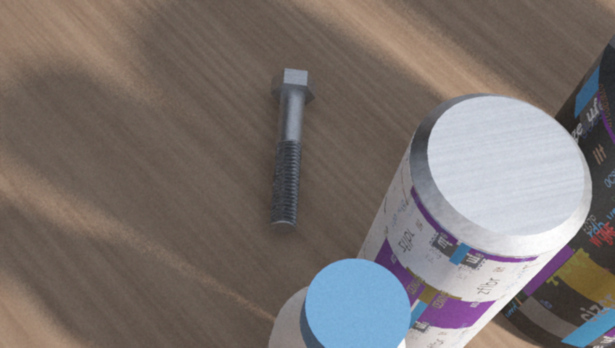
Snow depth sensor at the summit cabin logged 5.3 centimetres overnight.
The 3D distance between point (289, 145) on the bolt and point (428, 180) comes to 14.6 centimetres.
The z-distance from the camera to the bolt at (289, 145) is 35.4 centimetres.
